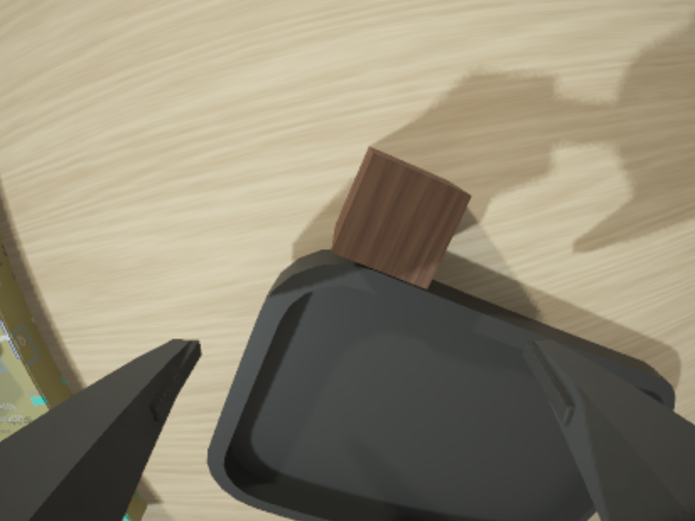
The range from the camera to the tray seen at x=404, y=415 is 16 cm.
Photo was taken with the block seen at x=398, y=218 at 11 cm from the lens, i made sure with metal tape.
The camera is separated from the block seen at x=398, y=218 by 11 cm.
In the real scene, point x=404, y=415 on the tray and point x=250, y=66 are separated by 14 cm, point to point.
